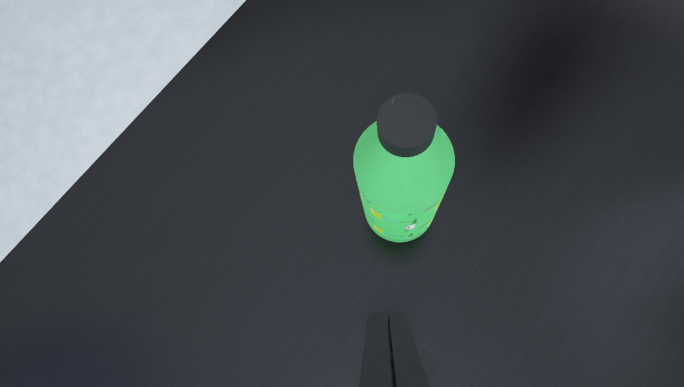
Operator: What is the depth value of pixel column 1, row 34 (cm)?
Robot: 171.2cm
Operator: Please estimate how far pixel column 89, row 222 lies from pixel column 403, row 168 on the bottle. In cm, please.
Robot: 33.9cm
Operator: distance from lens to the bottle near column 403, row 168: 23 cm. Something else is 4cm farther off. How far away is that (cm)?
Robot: 27cm
